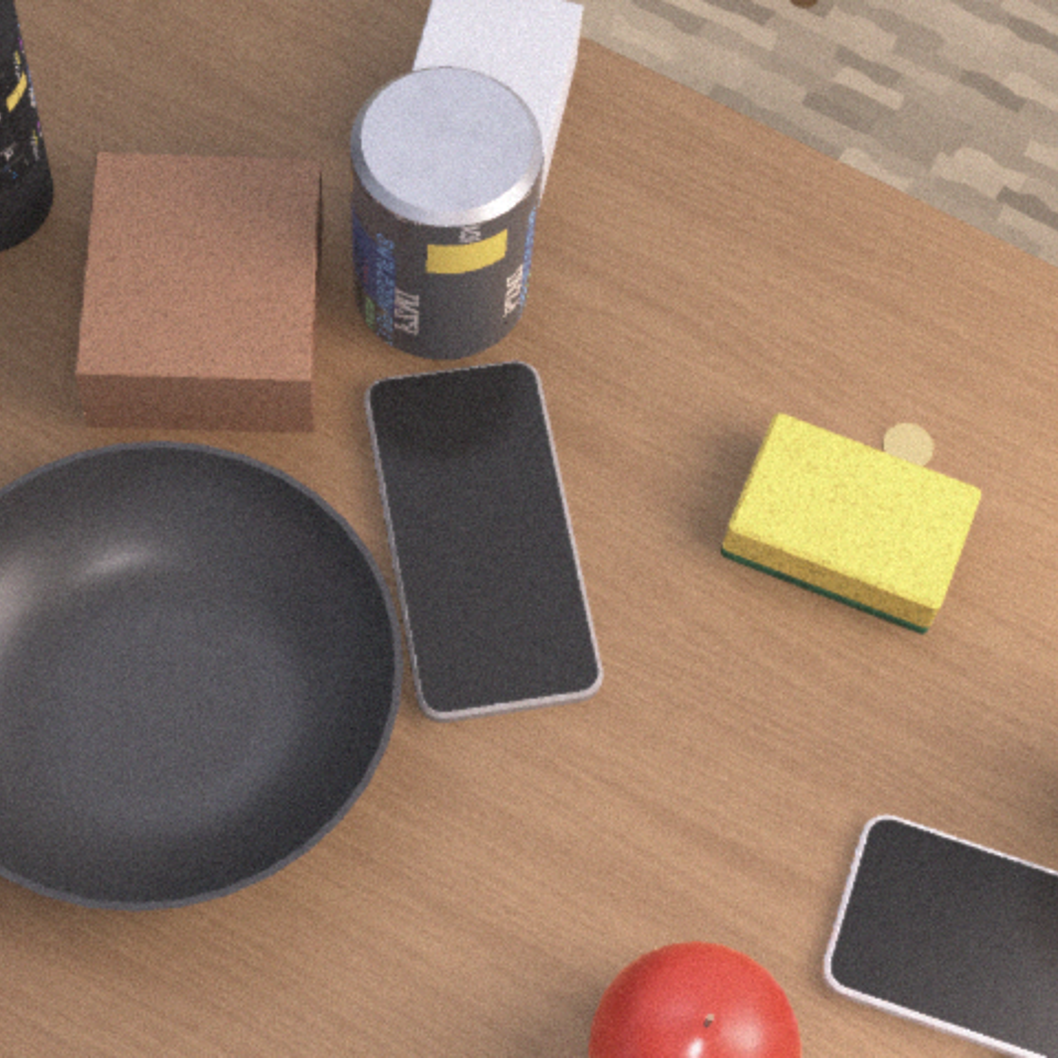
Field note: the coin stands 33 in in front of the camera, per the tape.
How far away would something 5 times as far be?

165 in

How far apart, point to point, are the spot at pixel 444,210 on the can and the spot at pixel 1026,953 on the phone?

11.7 in

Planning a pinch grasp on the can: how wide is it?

2.4 in

